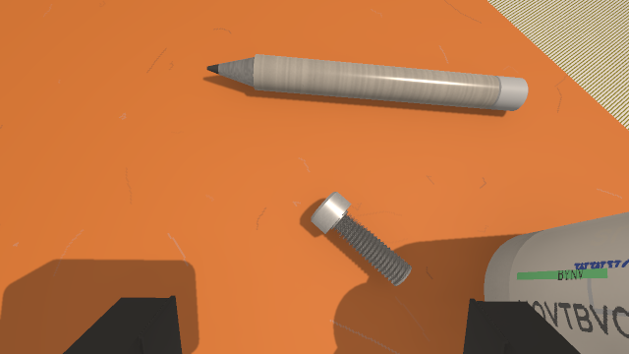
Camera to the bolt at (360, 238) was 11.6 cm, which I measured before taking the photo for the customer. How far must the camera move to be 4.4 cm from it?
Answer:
7.2 cm
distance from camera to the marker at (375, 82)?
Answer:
roughly 13.7 cm
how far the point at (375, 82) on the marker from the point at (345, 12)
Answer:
roughly 5.6 cm
